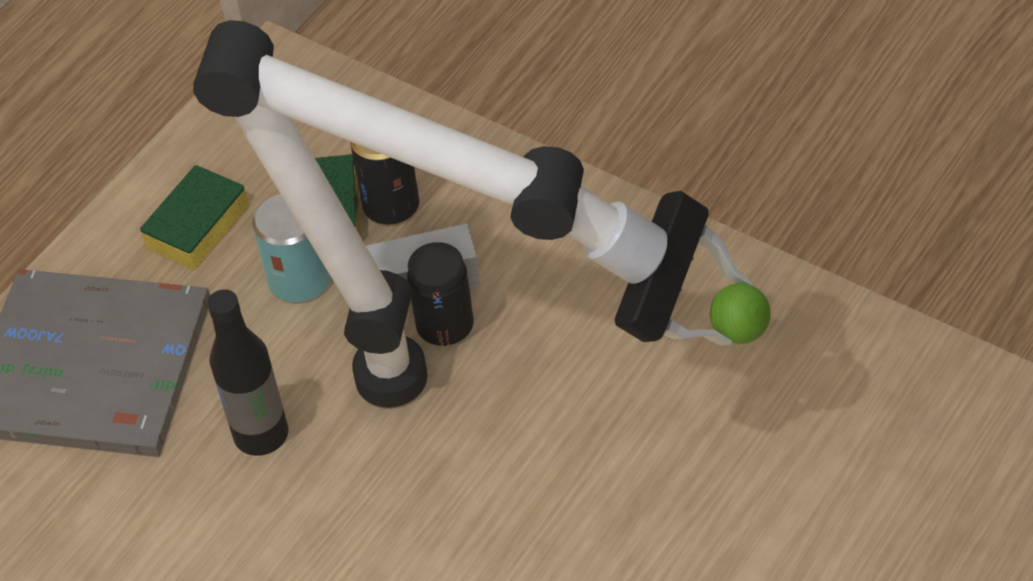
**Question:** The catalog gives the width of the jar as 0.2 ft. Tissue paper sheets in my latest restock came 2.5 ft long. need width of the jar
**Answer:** 0.2 ft

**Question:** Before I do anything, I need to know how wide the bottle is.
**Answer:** ~0.2 ft

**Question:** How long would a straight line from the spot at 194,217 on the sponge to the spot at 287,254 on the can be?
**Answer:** ~0.5 ft

